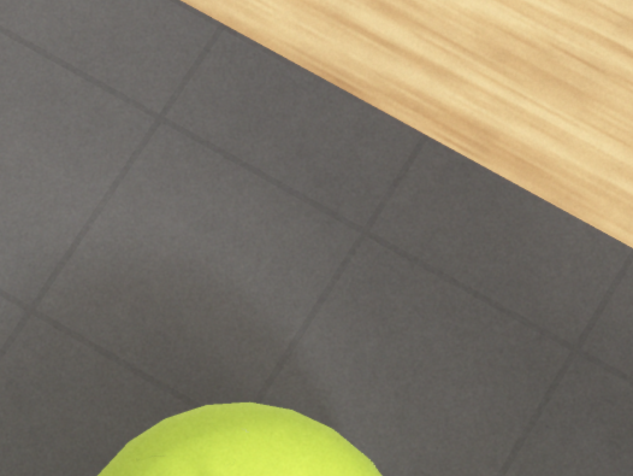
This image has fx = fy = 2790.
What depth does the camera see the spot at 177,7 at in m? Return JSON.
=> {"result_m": 0.561}
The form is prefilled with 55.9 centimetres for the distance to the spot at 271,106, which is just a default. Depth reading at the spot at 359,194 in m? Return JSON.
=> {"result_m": 0.546}
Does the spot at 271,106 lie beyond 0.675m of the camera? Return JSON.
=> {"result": false}
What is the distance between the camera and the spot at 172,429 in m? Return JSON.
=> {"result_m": 0.479}
